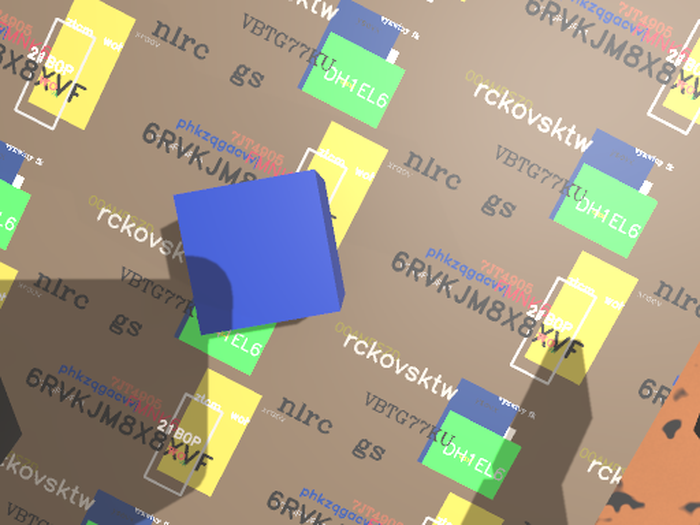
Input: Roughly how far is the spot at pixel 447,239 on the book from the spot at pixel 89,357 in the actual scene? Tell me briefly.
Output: The distance is about 3.1 inches.
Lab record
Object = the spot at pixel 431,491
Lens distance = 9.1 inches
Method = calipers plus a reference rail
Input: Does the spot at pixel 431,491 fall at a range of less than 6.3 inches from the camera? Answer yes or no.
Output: No
